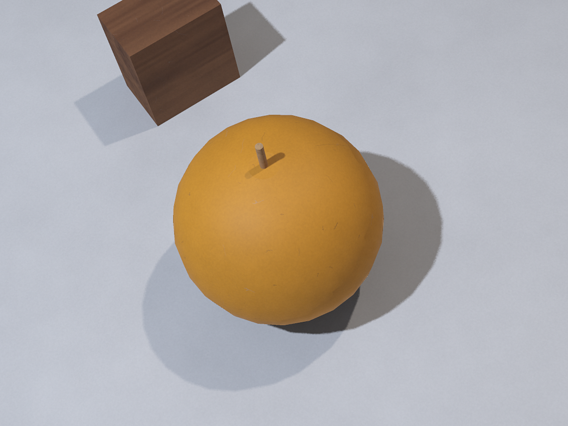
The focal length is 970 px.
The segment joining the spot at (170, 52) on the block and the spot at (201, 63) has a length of 17 millimeters.
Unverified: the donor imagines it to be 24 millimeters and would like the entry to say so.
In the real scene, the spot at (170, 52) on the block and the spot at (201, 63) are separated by 17 millimeters, point to point.
